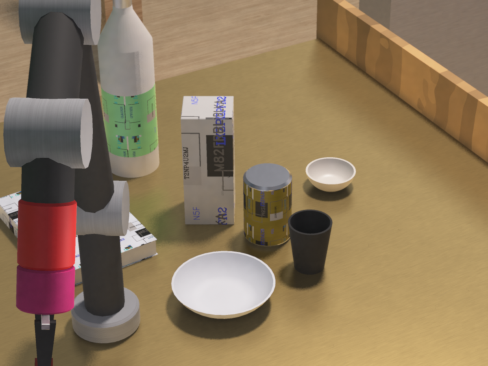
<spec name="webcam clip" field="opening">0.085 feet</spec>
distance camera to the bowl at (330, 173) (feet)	7
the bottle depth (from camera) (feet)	7
